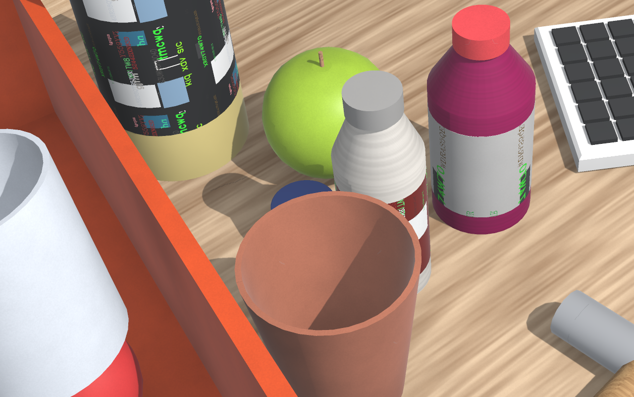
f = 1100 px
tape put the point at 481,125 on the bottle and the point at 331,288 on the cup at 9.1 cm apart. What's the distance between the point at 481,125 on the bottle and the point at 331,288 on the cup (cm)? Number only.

9.1

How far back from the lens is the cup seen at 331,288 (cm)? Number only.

45

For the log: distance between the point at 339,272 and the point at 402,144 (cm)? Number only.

6

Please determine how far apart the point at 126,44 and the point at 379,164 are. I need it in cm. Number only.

13.6

